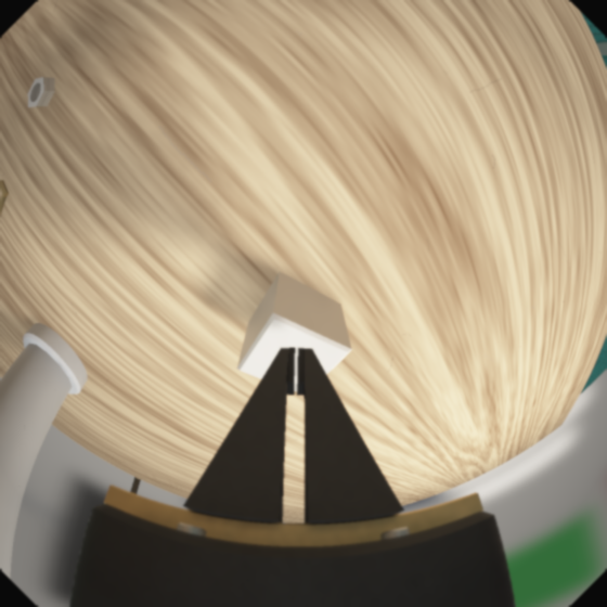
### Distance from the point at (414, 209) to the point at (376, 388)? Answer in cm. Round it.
roughly 14 cm

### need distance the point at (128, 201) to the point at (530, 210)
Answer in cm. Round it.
roughly 24 cm

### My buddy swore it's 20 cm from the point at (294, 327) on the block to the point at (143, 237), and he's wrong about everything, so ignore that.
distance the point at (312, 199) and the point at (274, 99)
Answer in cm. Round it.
roughly 5 cm

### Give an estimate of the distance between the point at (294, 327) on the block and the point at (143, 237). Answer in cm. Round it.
roughly 10 cm

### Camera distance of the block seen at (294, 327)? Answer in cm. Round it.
roughly 10 cm

